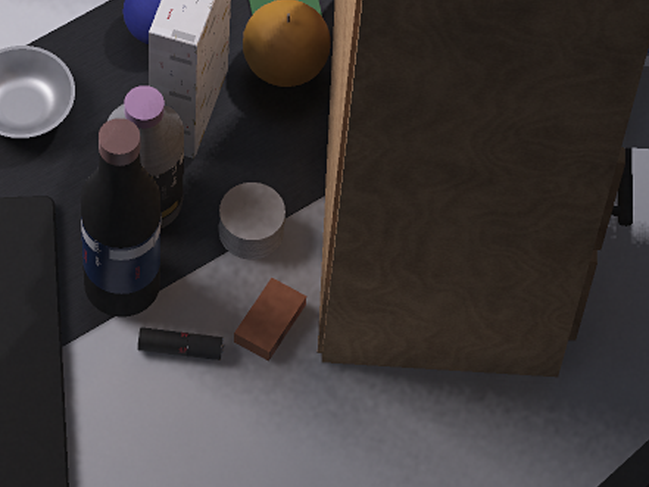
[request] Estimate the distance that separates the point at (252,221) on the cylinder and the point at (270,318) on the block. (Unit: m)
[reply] 0.08 meters
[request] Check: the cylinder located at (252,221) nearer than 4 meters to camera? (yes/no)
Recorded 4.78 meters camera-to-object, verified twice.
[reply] no
